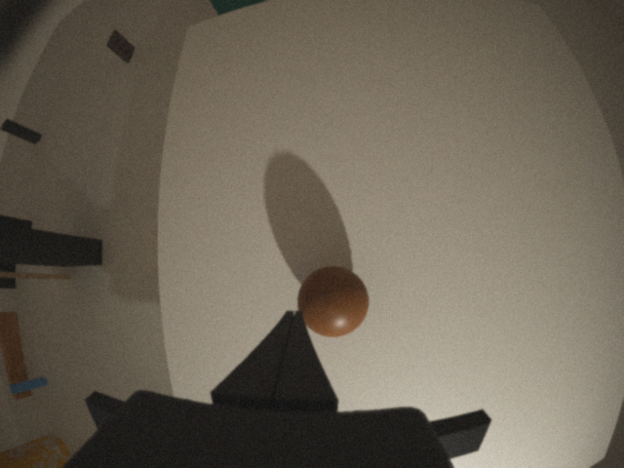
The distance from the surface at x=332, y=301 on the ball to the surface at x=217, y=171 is 0.218 m.
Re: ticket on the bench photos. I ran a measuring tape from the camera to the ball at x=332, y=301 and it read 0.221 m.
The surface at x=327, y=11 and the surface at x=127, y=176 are 1.449 m apart.
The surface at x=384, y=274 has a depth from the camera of 0.282 m.
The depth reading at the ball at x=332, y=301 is 0.221 m.
